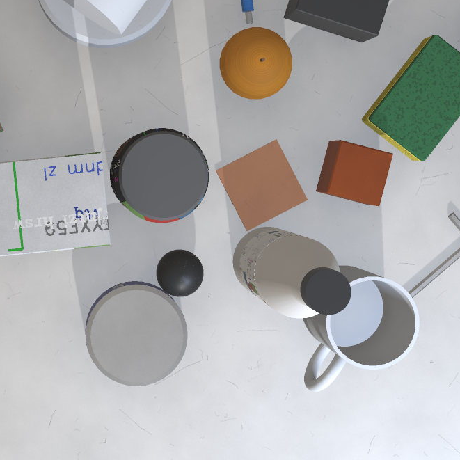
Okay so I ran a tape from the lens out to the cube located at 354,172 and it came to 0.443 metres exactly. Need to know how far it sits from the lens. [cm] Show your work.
Distance ≈ 44.3 cm (as stated)
There's nothing to calculate: the depth is 44.3 cm.
